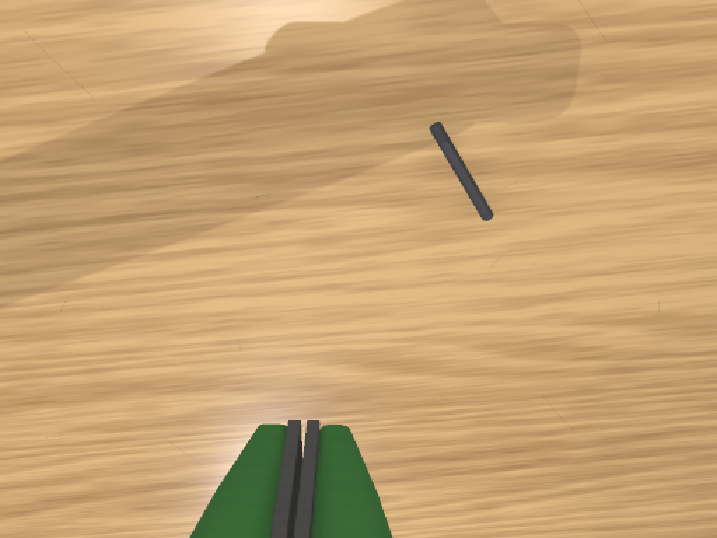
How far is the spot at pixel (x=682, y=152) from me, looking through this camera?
About 34.1 cm.
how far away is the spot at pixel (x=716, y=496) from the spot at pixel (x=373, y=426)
About 25.5 cm.
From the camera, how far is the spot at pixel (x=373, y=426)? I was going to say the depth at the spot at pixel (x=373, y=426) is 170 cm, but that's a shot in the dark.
About 42.9 cm.
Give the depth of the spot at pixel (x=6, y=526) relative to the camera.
About 46.9 cm.
